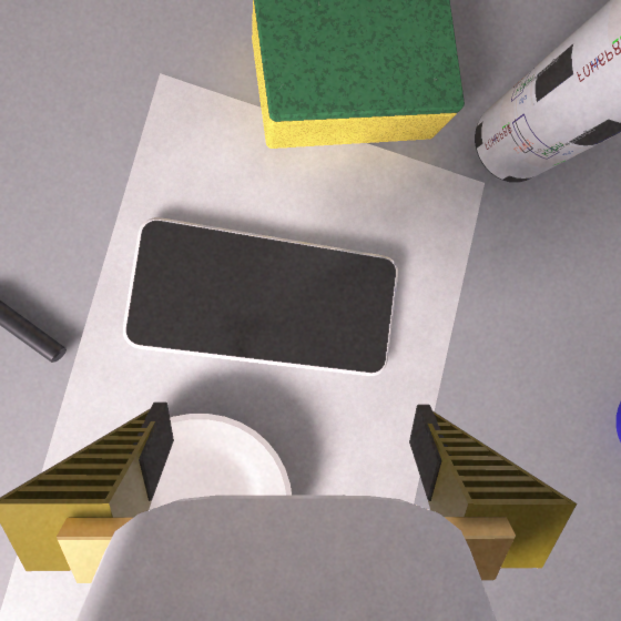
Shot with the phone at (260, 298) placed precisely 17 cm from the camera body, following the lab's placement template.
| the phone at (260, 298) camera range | 17 cm. |
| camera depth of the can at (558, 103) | 14.5 cm. |
